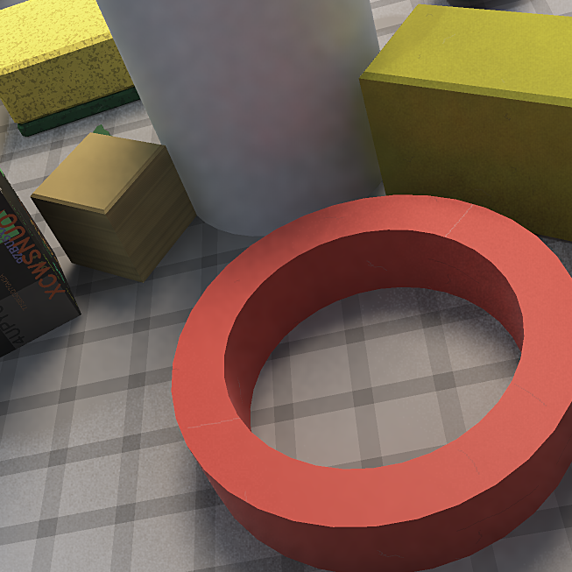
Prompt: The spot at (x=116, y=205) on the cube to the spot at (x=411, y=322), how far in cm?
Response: 9.7 centimeters

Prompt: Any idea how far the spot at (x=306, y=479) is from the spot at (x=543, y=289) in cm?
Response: 7.5 centimeters

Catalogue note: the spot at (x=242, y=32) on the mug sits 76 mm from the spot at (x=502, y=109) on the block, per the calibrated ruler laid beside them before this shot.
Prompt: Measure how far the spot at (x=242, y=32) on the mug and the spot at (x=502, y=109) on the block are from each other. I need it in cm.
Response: 7.6 centimeters

